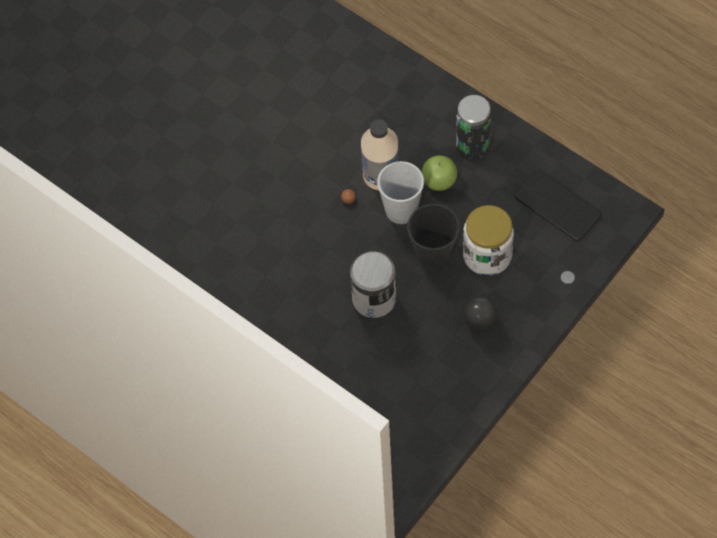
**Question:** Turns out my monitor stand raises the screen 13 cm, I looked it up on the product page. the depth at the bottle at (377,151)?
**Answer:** Estimated at 346 cm.

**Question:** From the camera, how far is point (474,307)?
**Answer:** Roughly 339 cm.

